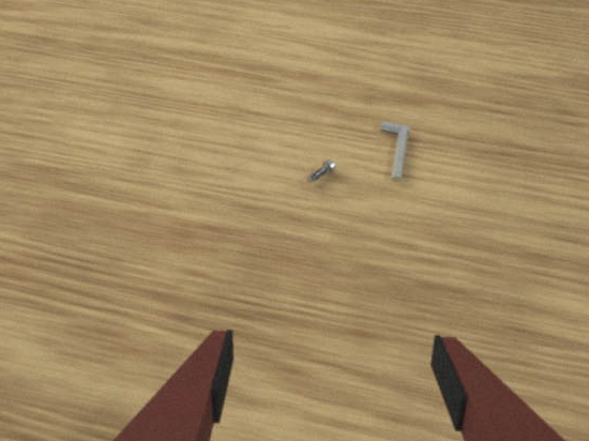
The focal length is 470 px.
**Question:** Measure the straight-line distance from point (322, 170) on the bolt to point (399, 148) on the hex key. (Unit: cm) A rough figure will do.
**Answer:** 7

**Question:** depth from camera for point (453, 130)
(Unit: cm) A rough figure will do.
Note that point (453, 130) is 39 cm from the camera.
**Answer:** 39

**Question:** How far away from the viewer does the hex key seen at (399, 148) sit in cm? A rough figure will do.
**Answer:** 37

